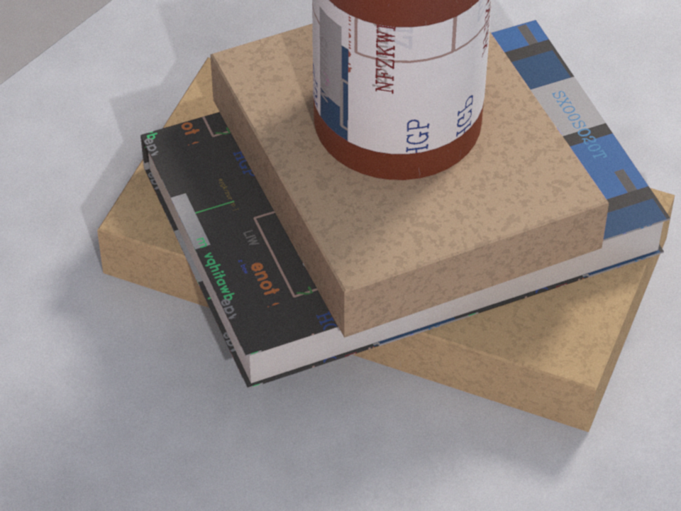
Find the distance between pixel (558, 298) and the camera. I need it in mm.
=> 806
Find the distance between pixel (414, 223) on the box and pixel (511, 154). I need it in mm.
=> 52
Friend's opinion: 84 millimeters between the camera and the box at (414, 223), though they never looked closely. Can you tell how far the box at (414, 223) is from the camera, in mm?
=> 765
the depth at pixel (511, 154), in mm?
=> 788
